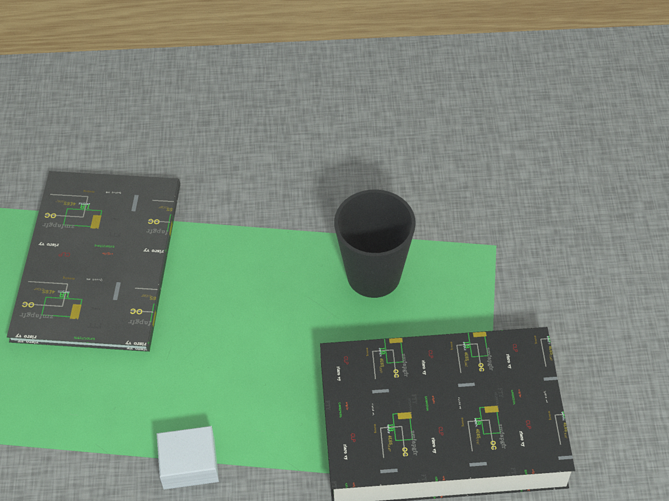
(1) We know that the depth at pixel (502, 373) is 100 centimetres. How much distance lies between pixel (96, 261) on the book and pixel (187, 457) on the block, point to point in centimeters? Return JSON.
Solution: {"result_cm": 21}
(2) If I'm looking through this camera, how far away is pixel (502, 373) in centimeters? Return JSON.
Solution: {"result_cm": 100}
